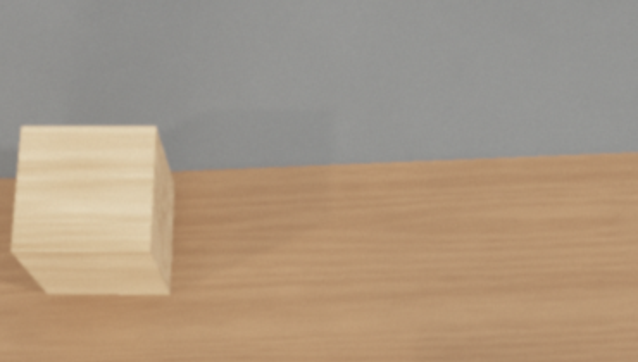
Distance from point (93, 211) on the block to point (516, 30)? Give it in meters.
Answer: ~0.165 m
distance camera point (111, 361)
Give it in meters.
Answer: Depth: 0.347 m.
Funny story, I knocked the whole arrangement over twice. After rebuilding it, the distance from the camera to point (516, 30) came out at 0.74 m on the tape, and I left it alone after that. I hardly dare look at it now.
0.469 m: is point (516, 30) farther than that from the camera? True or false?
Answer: True
